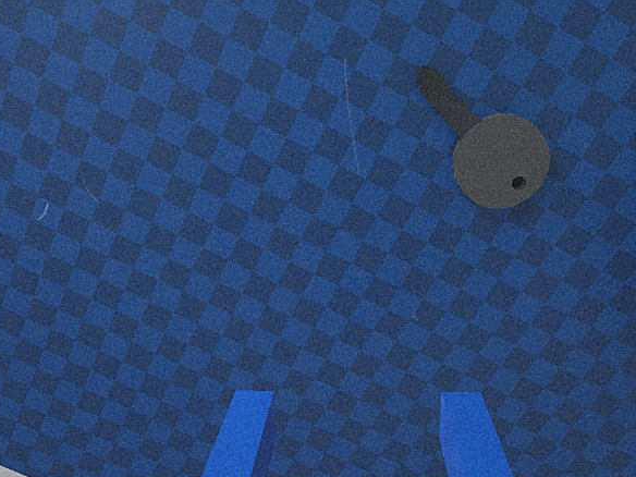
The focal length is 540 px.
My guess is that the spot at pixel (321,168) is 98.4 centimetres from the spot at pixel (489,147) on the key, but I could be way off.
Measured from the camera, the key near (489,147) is 14.8 centimetres away.
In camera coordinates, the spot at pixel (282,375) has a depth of 18.2 centimetres.
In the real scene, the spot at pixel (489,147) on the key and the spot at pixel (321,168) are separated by 4.7 centimetres, point to point.
